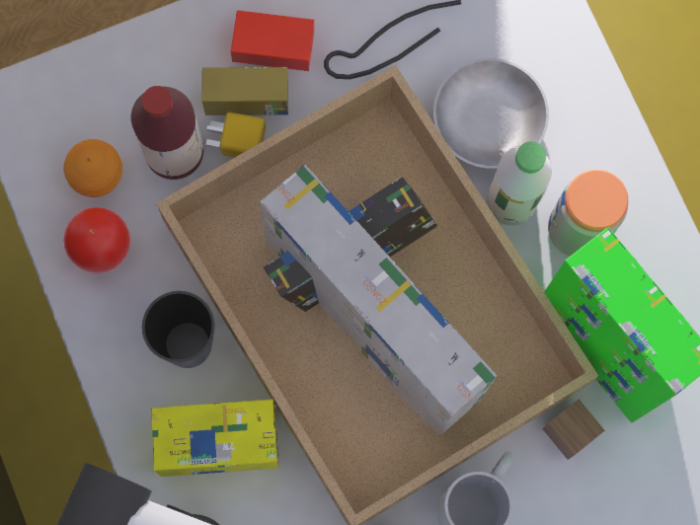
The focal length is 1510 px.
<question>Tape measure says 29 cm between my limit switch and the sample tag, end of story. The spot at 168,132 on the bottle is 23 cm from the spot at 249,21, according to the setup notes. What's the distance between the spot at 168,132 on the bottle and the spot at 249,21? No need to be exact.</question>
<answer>23 cm</answer>
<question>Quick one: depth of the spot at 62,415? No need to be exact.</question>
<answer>254 cm</answer>
